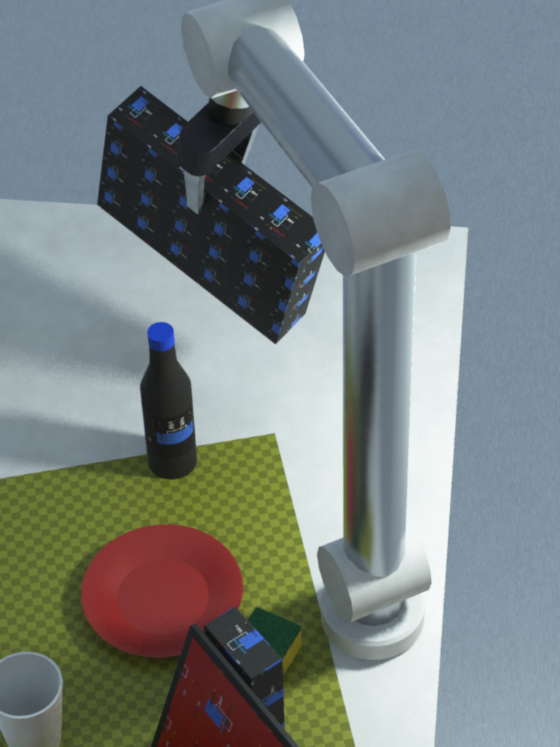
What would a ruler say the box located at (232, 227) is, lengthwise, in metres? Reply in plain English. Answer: Probably 0.3 m.
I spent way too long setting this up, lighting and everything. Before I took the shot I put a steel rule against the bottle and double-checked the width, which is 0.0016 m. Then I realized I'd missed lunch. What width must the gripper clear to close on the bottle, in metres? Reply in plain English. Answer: That 0.0016 m doesn't fit this picture. I'd estimate 0.06 m.
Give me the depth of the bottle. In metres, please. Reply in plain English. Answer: Roughly 2.36 m.
